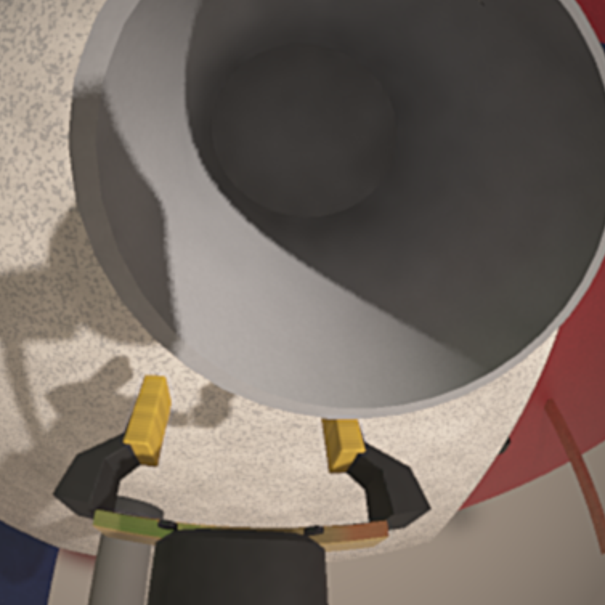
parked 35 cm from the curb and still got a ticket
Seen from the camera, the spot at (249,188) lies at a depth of 10.9 cm.
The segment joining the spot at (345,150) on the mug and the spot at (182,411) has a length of 17.8 cm.
